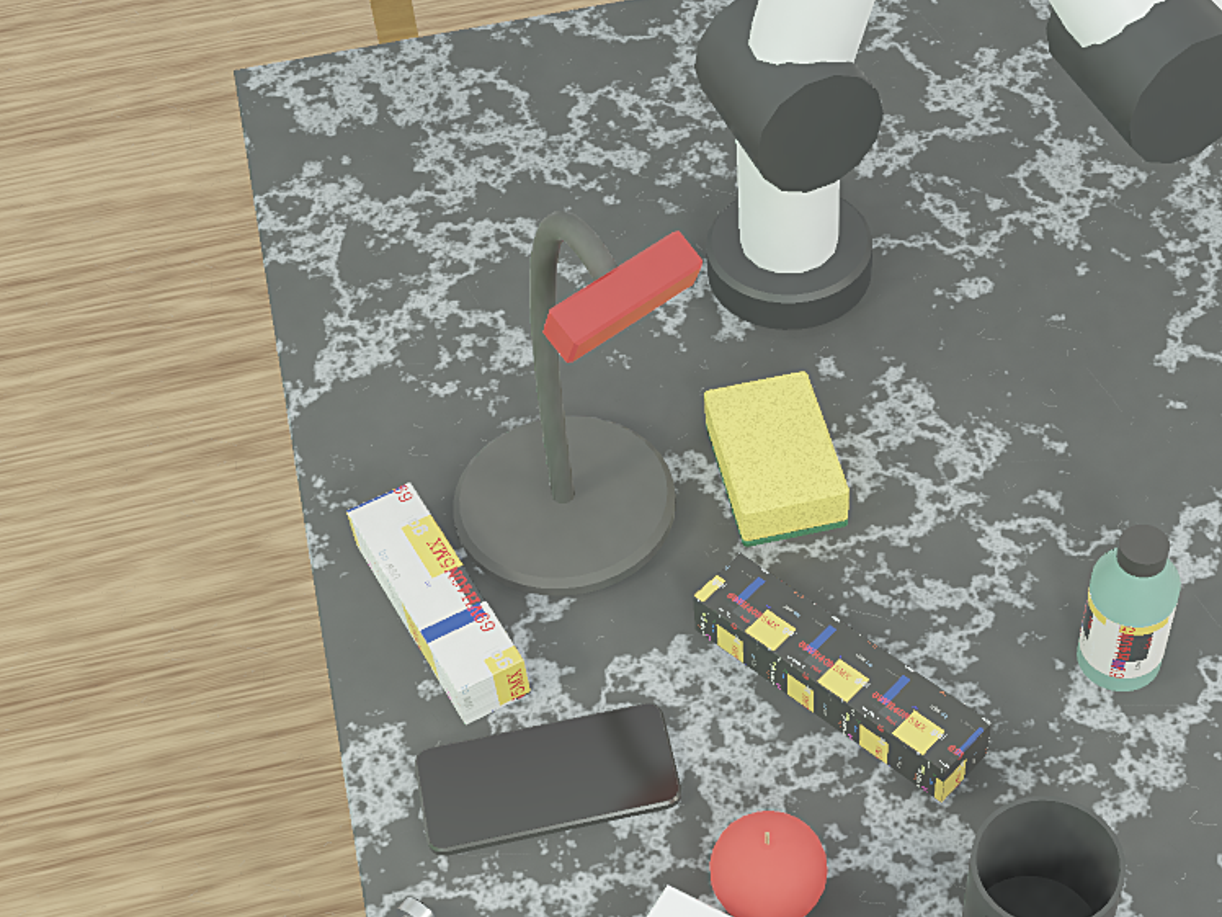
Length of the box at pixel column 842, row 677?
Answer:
20.6 cm
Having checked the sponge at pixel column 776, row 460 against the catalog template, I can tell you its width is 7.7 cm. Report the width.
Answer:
7.7 cm
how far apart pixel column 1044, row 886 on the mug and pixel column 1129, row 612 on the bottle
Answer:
17.1 cm
